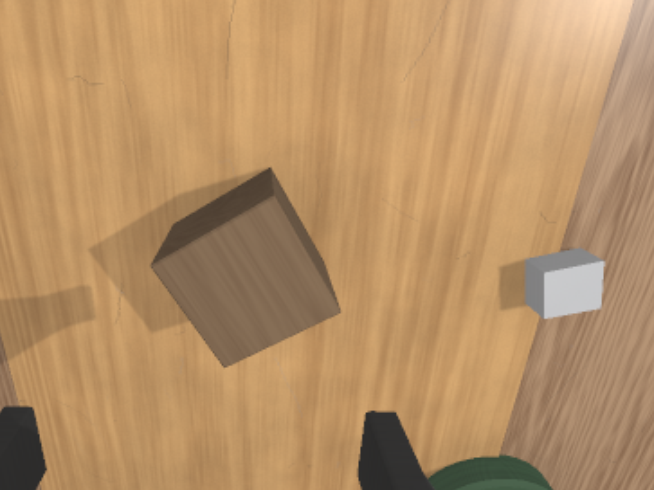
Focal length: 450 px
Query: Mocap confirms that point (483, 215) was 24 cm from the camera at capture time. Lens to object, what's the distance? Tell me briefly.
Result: The camera sees point (483, 215) at a depth of 24 cm.
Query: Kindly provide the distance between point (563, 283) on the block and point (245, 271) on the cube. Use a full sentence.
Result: In the real scene, point (563, 283) on the block and point (245, 271) on the cube are separated by 15.5 cm, point to point.
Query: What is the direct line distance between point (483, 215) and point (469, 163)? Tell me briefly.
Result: The Euclidean distance from point (483, 215) to point (469, 163) measures 2.7 cm.
